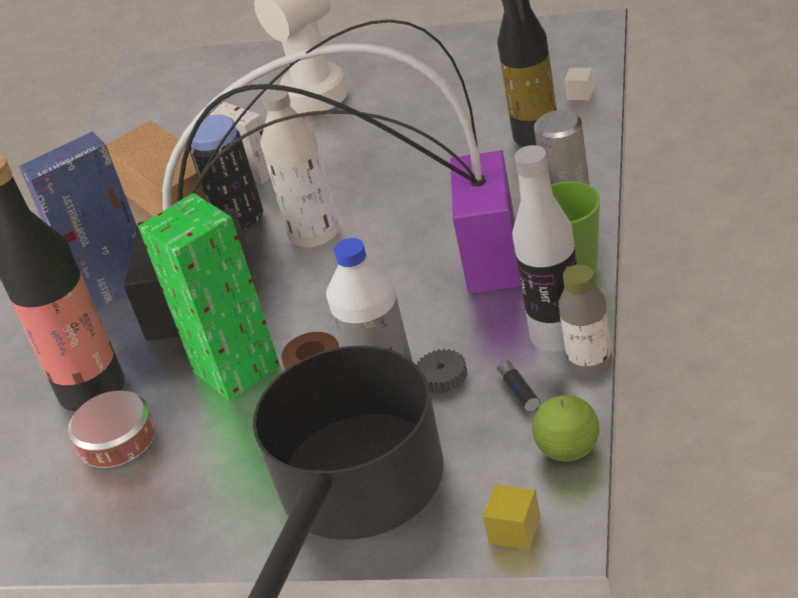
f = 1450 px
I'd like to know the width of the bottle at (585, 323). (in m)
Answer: About 0.05 m
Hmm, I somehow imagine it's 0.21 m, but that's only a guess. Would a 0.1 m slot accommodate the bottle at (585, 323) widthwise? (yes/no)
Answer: Yes
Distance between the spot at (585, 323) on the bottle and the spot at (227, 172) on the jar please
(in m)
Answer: About 0.52 m
